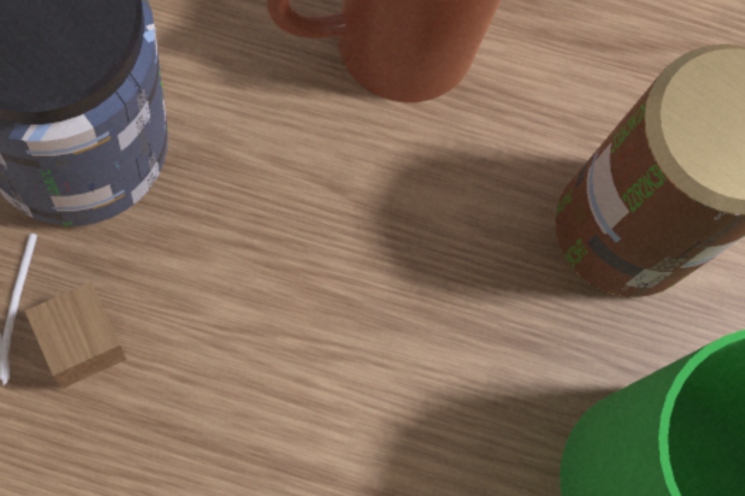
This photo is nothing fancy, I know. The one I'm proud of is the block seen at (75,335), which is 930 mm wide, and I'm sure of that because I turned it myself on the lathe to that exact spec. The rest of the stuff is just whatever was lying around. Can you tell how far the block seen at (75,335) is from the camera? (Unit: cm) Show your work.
930 mm can't be right, so I'll go by the picture.
Physical size: about 2.9 cm
Edges: (43, 349), (107, 321)
Size in pixels = sqrt((107 - 43)^2 + (349 - 321)^2) = 70 px
Focal length: about 1110 px
Depth = focal length * physical size / size in pixels = 1110 * 2.9 / 70 = 46.0 cm
